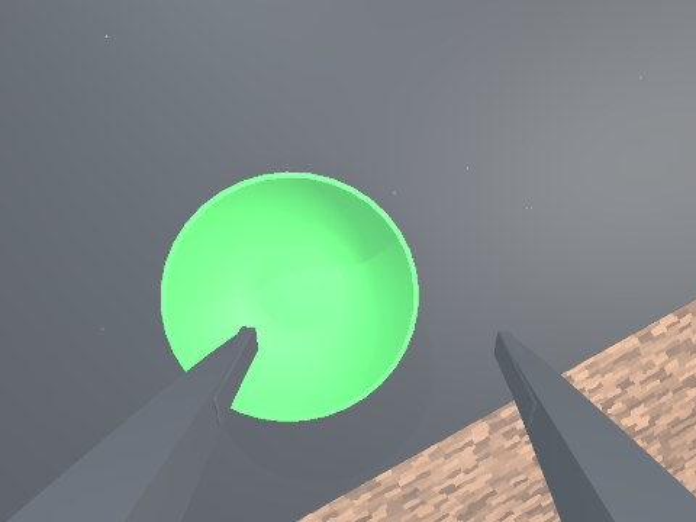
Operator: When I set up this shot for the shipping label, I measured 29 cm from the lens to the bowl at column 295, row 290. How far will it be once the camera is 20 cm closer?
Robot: 9 cm
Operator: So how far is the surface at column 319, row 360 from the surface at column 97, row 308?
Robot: 16.4 cm
